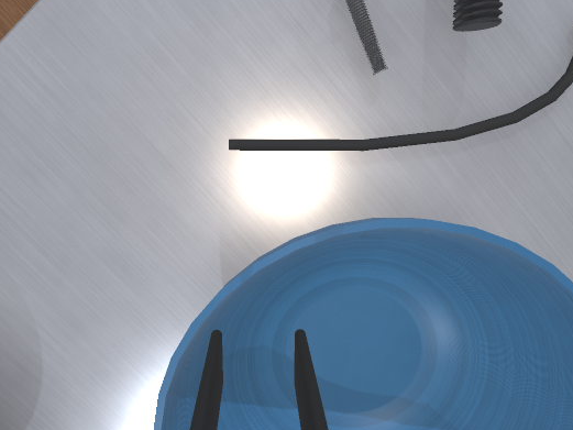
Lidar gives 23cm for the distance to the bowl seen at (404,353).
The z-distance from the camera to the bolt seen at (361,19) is 19cm.
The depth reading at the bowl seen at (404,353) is 23cm.
